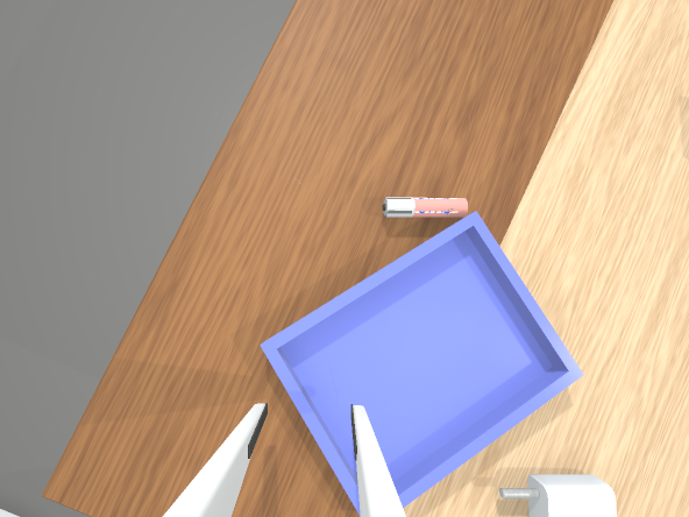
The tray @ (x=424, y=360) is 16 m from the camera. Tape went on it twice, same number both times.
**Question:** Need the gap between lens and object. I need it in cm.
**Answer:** I think there's been a mix-up: it looks like 16.2 cm, not 16 m.

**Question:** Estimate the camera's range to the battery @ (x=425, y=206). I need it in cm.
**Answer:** 16.5 cm

